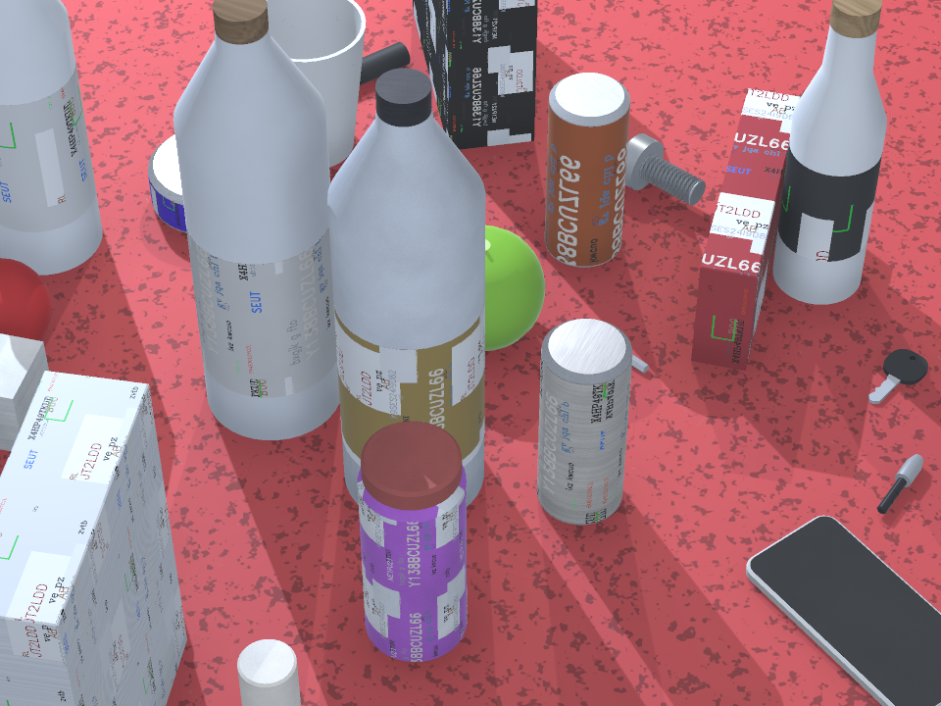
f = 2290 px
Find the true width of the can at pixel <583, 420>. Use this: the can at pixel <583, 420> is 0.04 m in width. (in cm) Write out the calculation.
Actual size ~ 4.0 cm (your figure)
There's nothing to calculate: the width is 4.0 cm.
